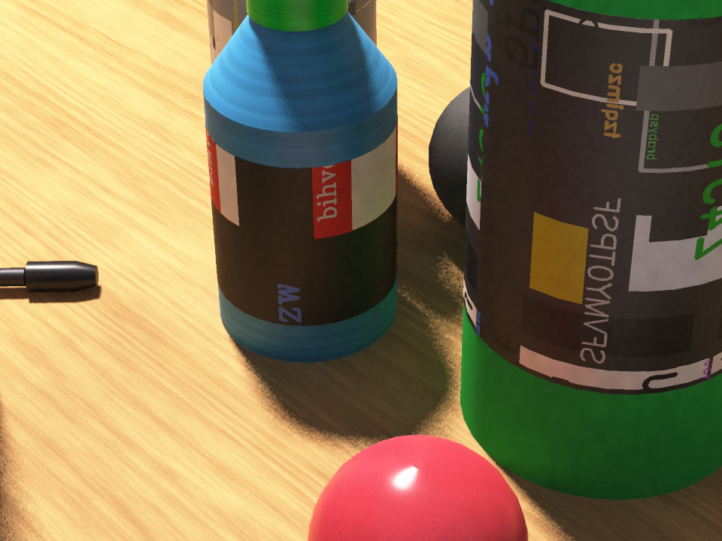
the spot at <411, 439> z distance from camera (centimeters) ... 42
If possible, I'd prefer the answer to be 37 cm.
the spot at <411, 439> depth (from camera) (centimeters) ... 42
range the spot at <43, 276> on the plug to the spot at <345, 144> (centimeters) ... 13
